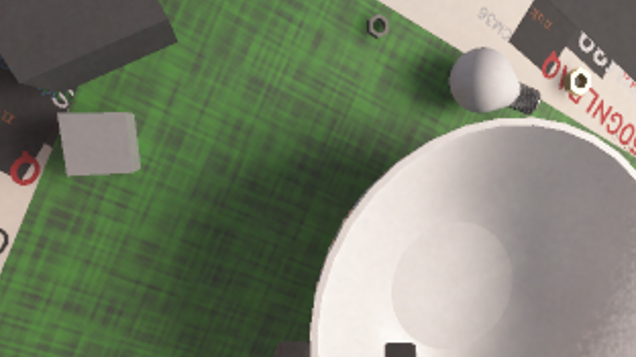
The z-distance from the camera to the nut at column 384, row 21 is 273 mm.
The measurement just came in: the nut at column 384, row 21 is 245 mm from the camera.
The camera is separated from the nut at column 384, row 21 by 245 mm.
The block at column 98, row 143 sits 213 mm from the camera.
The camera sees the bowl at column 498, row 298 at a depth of 267 mm.
